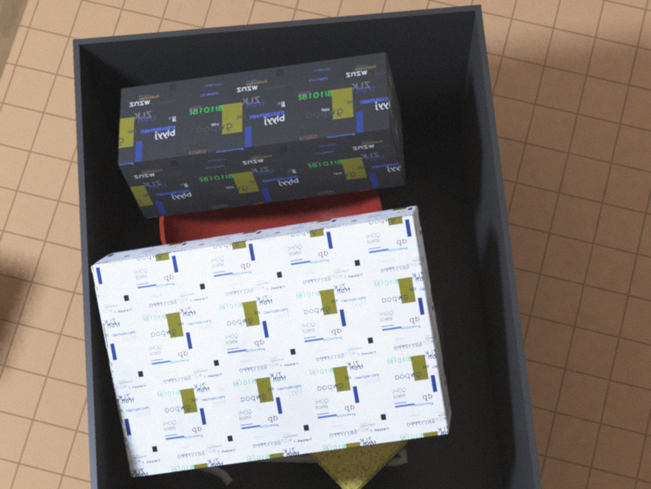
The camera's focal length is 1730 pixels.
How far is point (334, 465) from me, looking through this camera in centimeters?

128.2

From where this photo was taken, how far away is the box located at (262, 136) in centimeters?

121.7

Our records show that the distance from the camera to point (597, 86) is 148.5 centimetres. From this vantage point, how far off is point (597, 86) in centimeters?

148.5

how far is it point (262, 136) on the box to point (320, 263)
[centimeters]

10.6

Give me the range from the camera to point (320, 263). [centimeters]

117.6

